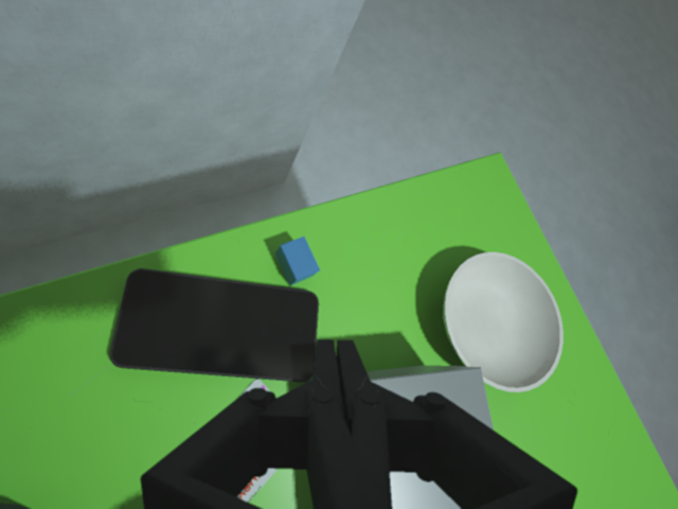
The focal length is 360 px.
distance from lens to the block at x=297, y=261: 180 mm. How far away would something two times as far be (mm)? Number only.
360
